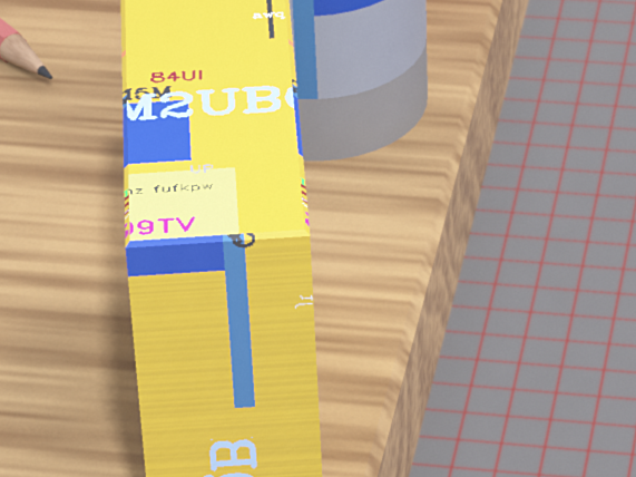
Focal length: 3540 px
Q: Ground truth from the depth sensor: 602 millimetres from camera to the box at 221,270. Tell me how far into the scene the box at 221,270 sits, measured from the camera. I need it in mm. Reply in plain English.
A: In camera coordinates, the box at 221,270 has a depth of 602 millimetres.
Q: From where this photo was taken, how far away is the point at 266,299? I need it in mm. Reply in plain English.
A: The depth at the point at 266,299 is 606 millimetres.
